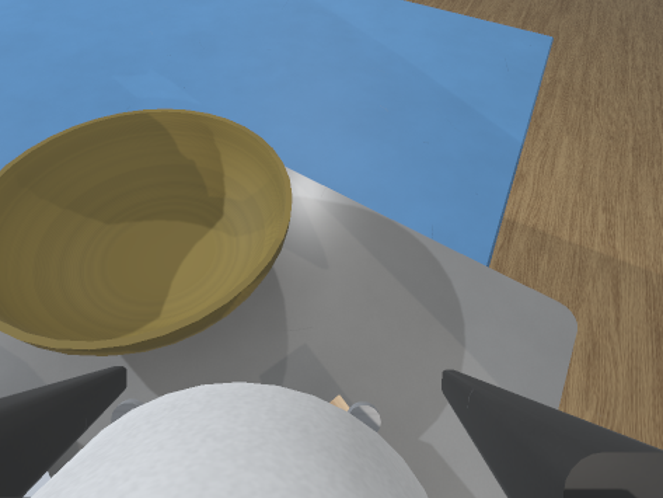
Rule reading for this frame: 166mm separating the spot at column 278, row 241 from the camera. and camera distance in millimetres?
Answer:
Using the given value, 166mm.
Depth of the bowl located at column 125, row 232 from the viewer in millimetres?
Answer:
The camera is 217mm from the bowl located at column 125, row 232.
